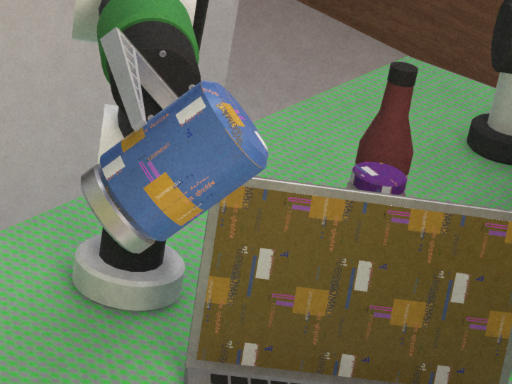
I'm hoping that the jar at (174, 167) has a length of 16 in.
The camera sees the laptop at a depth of 57.9 in.
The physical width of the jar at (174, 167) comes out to 2.6 in.
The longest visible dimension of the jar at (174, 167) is 4.7 in.
